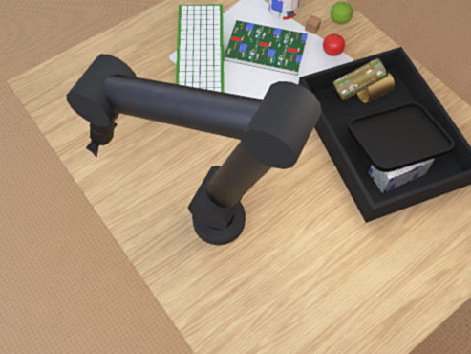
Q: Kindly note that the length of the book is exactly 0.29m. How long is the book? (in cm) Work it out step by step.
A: Actual span ≈ 29.0 cm (given)
No estimate is needed, so the answer is 29.0 cm.
